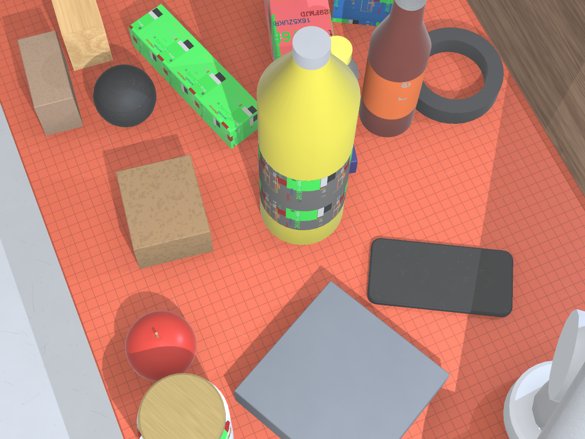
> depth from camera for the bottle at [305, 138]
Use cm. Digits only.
82.7
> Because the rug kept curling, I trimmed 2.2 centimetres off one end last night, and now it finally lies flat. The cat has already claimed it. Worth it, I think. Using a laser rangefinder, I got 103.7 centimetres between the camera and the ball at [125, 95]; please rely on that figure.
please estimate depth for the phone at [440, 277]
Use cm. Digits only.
102.1
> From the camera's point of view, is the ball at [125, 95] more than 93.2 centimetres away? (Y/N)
Y.
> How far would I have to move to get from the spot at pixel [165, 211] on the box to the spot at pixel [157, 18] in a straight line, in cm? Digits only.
23.9
